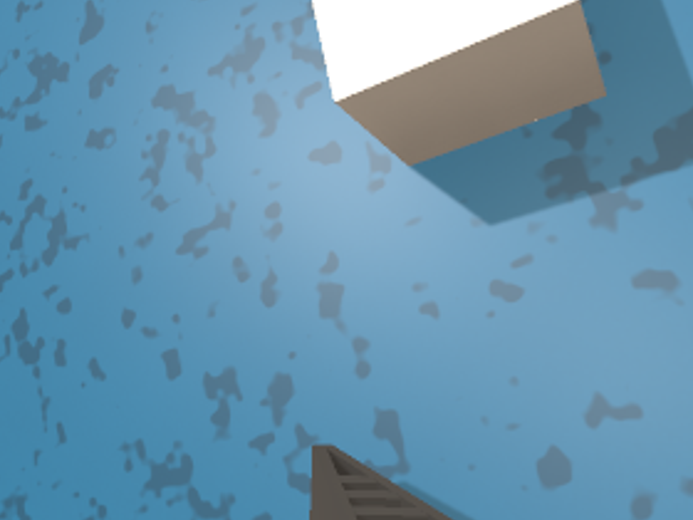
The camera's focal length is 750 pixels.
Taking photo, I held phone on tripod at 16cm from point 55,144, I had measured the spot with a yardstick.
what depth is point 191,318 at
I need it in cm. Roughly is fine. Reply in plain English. The z-distance from the camera to point 191,318 is 14cm.
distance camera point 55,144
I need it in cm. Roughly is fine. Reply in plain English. The distance between the lens and point 55,144 is 16cm.
